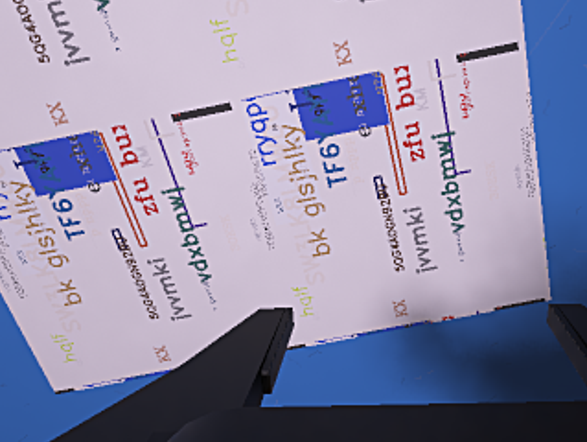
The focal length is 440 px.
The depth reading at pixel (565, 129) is 194 millimeters.
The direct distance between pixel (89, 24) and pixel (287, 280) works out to 154 millimeters.
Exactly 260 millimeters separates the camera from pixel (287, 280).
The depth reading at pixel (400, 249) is 240 millimeters.
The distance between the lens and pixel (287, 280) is 260 millimeters.
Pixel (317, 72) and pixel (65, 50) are 119 millimeters apart.
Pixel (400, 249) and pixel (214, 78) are 130 millimeters apart.
